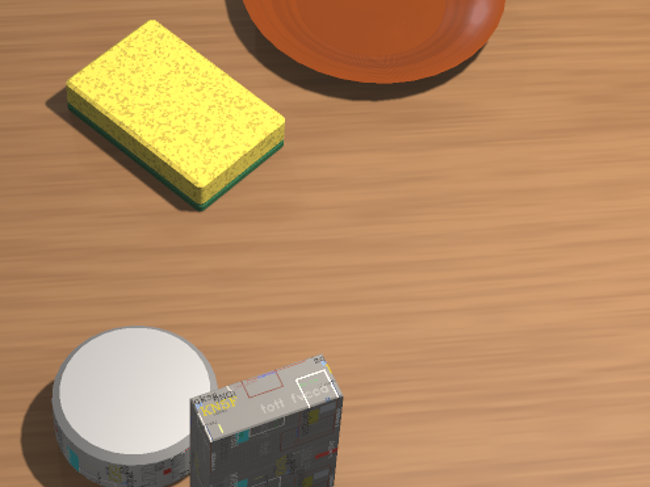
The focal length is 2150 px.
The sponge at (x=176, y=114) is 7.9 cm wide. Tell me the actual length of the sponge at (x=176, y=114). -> 11.9 cm.
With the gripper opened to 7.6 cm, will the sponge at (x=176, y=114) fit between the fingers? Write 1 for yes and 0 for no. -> 0
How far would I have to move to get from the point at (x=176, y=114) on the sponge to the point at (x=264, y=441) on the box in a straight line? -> Straight line: 26.8 cm.
